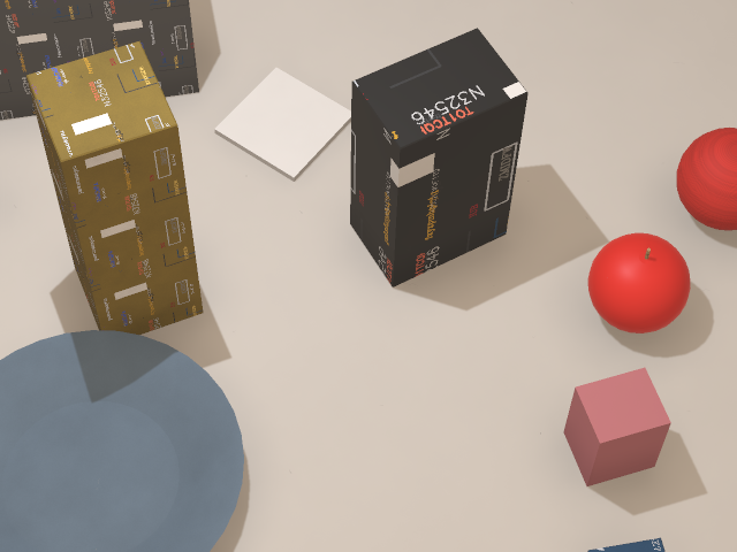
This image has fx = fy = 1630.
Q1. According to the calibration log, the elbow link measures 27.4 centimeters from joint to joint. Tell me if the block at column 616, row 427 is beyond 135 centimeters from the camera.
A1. no

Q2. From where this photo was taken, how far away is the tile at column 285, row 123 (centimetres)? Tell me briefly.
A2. Approximately 122.2 centimeters.

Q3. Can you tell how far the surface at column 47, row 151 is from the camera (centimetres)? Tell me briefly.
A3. Close to 101.7 centimeters.

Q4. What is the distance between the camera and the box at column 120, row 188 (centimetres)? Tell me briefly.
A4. 98.4 centimeters.

